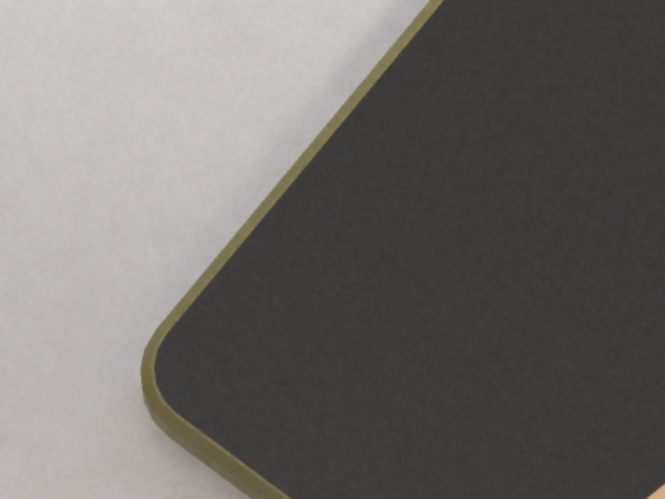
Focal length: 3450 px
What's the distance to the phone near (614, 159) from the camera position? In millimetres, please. 504 mm
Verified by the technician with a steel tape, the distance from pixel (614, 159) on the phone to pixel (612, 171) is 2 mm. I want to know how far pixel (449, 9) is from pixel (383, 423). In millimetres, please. 69 mm
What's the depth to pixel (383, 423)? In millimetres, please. 524 mm
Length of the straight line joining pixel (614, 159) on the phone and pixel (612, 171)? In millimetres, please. 2 mm
